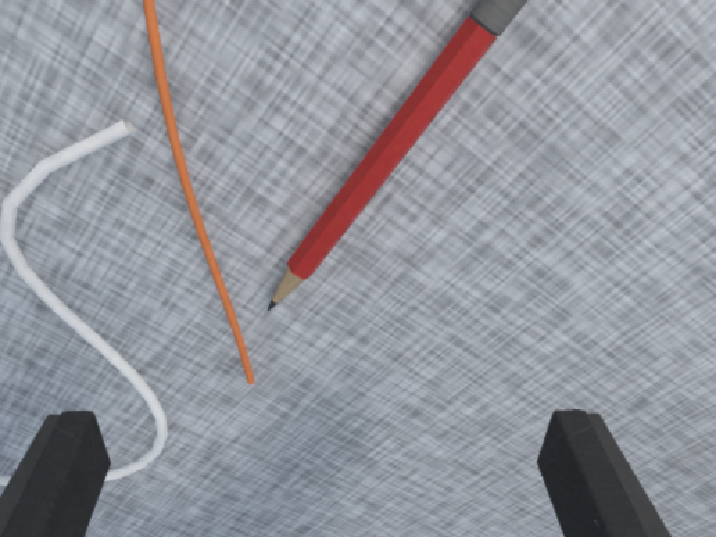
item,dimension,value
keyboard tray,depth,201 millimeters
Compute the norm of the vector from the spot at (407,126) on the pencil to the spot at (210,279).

Approximately 93 millimeters

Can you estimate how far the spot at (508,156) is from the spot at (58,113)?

Approximately 141 millimeters

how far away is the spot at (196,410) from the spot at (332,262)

Approximately 101 millimeters

